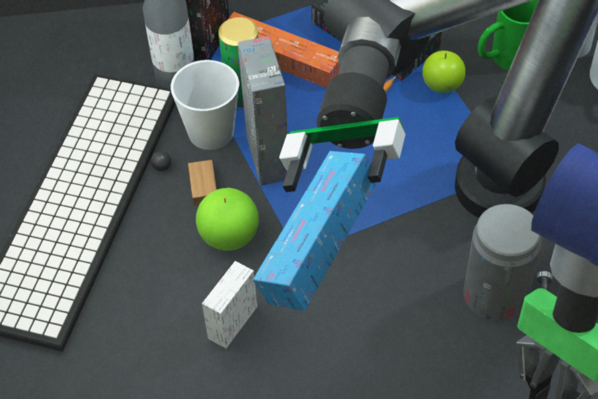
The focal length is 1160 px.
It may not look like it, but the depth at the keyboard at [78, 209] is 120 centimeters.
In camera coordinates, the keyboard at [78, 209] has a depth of 120 centimeters.
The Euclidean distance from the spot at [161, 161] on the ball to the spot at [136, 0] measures 107.1 centimeters.
